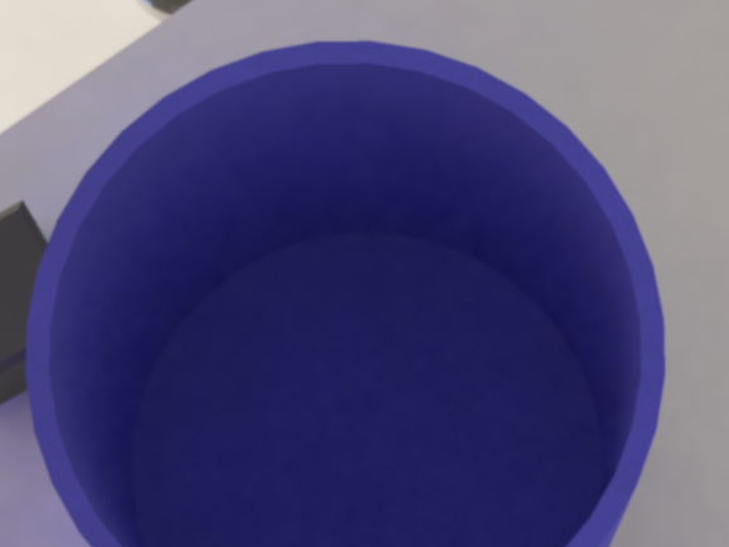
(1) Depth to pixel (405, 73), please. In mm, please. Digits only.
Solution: 383
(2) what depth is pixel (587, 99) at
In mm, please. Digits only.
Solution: 486
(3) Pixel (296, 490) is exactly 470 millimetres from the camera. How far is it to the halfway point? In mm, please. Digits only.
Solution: 235
